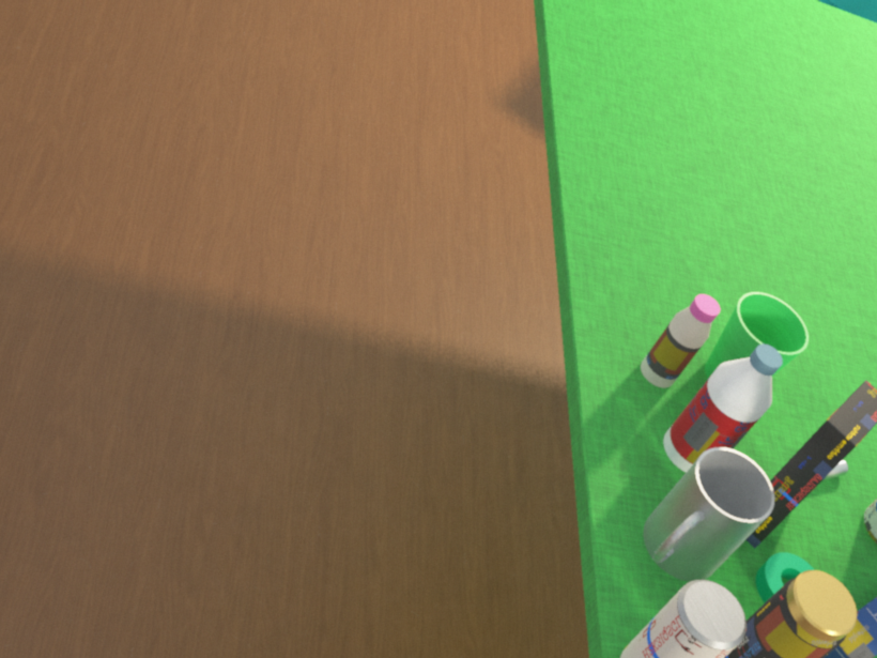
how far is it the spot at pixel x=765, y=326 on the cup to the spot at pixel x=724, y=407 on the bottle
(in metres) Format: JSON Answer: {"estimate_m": 0.22}
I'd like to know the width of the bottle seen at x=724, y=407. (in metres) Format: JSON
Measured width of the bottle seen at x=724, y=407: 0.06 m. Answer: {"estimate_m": 0.06}
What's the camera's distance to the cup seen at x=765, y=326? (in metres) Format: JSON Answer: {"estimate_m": 1.33}
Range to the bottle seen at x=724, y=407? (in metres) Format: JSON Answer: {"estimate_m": 1.15}
